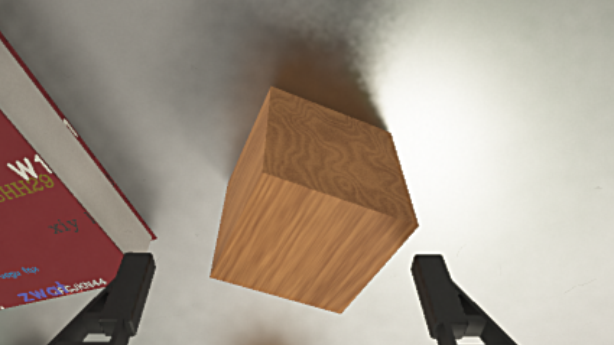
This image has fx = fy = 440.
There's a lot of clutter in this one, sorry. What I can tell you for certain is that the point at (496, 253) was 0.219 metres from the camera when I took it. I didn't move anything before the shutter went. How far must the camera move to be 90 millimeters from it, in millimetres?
129 millimeters
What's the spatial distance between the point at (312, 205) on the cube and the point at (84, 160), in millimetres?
103 millimeters
